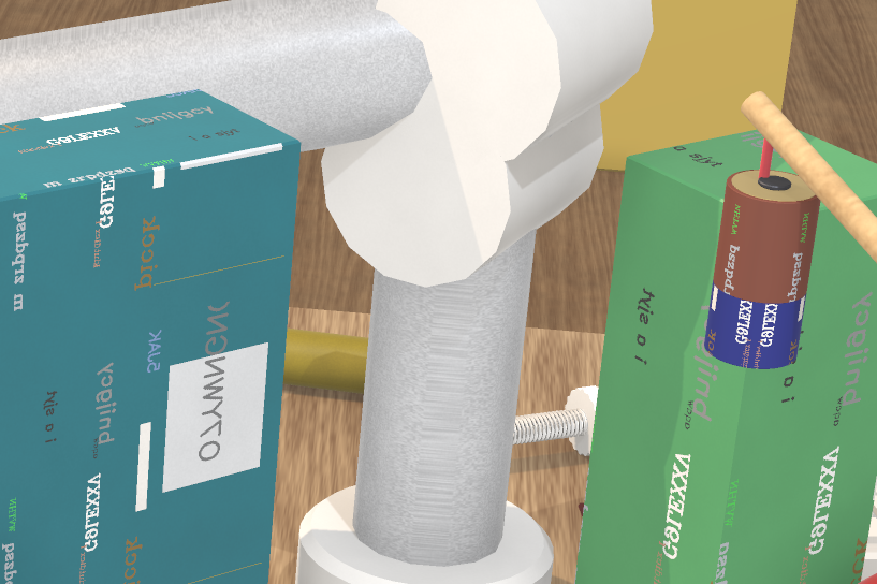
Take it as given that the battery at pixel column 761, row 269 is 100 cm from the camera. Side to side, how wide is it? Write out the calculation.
Depth ≈ 100.0 cm, as given
Edge pixels: (715, 262), (808, 275)
Size in pixels = √((808 - 715)² + (275 - 262)²) = 94 px
Focal length ≈ 3010 px
True size = depth · size in pixels / focal length = 100.0 · 94 / 3010 = 3.1 cm
